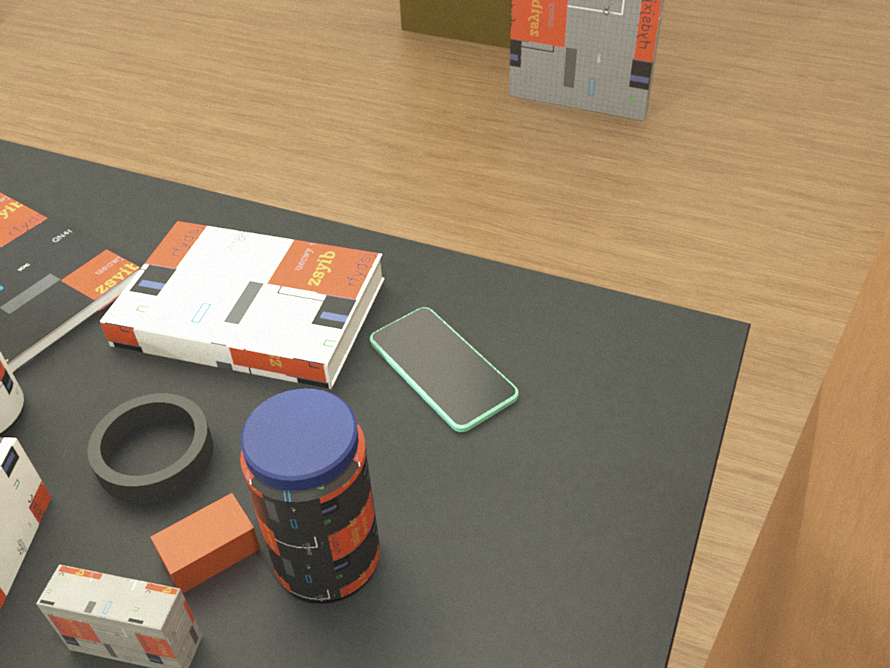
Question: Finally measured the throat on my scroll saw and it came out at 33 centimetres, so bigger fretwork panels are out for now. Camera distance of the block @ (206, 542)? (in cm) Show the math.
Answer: Physical size ~ 6.5 cm
Endpoints: (165, 565), (248, 520)
Size in the image = sqrt((248 - 165)**2 + (565 - 520)**2) = 94 px
Focal length ~ 880 px
Depth = focal length * physical size / size in the image = 880 * 6.5 / 94 = 60.9 cm
